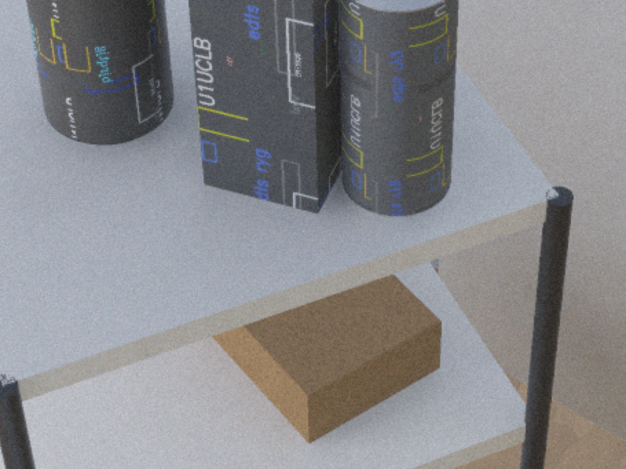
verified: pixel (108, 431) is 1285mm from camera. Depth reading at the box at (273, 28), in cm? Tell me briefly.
102.9cm from the camera.

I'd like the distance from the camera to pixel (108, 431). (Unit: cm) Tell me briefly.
You said it's 128.5cm.

